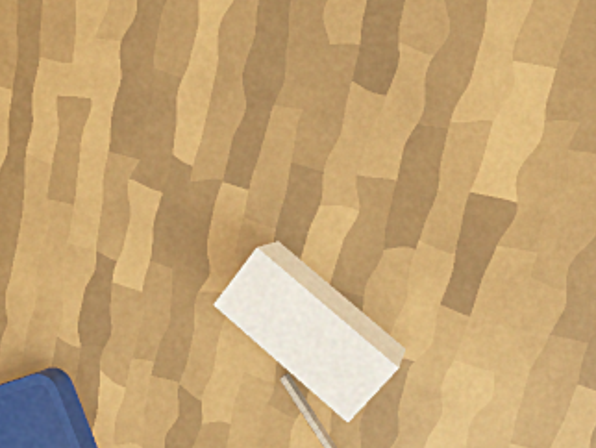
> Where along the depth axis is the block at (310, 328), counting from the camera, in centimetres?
31.1 cm
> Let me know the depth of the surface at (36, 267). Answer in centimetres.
39.7 cm
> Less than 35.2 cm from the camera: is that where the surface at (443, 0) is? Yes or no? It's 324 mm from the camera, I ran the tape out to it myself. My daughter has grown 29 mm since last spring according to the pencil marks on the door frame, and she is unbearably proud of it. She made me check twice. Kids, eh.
yes
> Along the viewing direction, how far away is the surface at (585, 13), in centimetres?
30.8 cm
